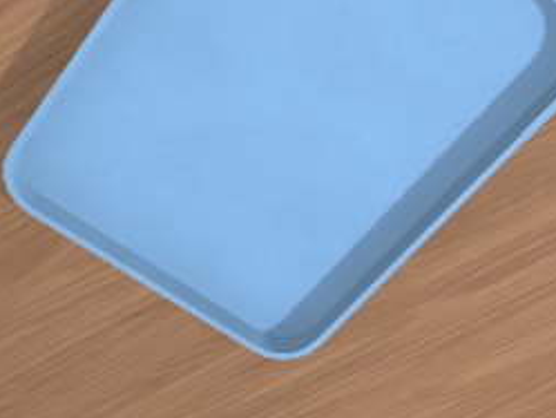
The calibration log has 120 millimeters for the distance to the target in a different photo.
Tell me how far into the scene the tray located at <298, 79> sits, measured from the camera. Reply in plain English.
About 405 millimeters.
